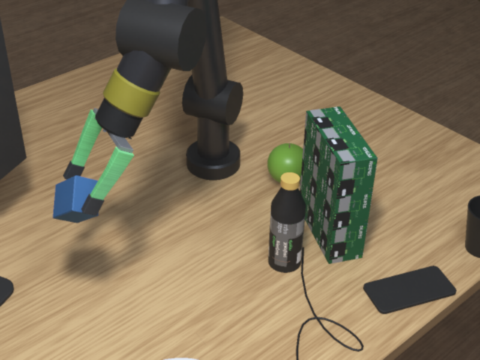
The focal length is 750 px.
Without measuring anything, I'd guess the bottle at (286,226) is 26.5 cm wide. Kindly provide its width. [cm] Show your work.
Distance from the camera: about 122.9 cm
Edges: (270, 221), (304, 223)
Apparent size = sqrt((304 - 270)^2 + (223 - 221)^2) = 34 px
Actual size = distance from the camera * apparent size / focal length = 122.9 * 34 / 750 = 5.6 cm
